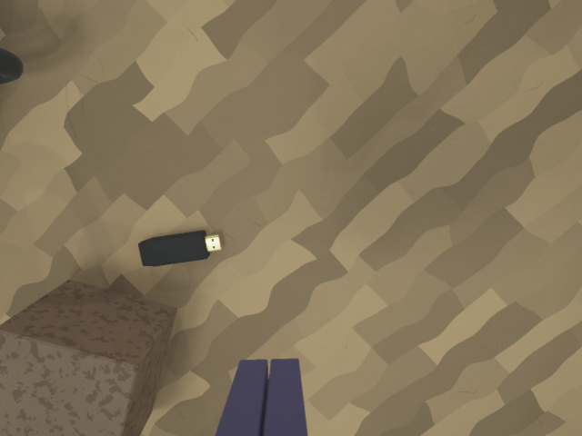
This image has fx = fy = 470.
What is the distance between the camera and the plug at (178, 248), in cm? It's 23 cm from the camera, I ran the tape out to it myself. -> The distance between the lens and the plug at (178, 248) is 23 cm.
